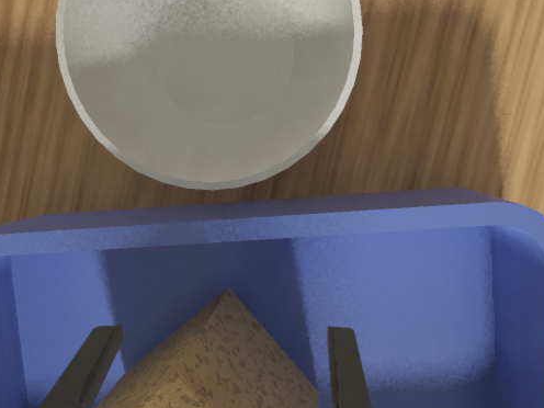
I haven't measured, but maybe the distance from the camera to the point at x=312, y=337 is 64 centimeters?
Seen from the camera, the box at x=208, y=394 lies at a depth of 15.4 centimeters.
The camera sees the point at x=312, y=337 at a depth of 23.5 centimeters.
